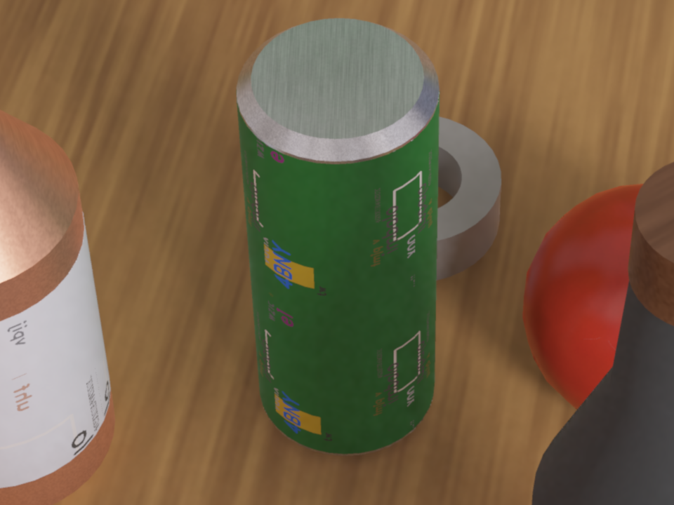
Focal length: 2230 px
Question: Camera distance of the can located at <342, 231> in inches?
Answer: 23 inches

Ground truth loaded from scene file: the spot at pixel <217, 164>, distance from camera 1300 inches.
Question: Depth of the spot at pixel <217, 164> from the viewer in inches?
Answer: 1300 inches can't be right. It looks like about 29.3 inches.

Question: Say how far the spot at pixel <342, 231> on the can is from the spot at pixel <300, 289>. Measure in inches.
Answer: 1.1 inches

